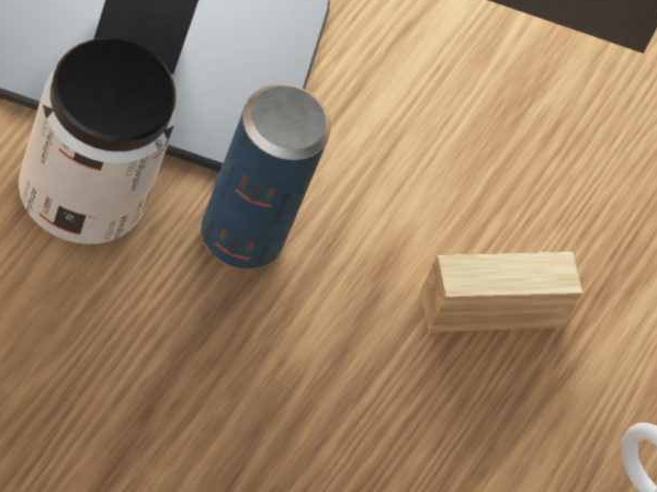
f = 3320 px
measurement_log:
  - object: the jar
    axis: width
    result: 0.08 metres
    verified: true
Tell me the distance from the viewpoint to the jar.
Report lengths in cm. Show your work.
Physical span ≈ 8.0 cm (from the question)
Endpoints: (35, 120), (161, 161)
Apparent span = √((161 - 35)² + (161 - 120)²) = 133 px
Depth = focal length · physical span / apparent span = 3320 · 8.0 / 133 = 199.7 cm
